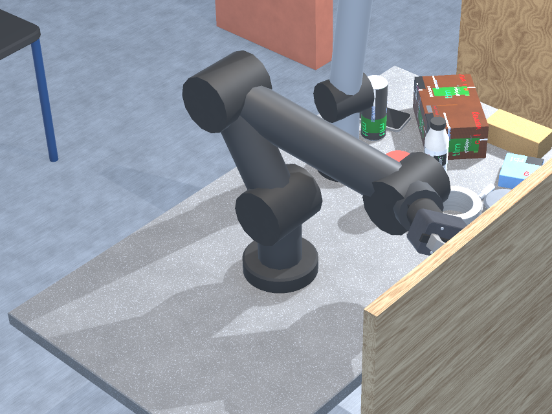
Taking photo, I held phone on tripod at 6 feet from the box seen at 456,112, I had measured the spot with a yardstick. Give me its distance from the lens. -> 6 feet
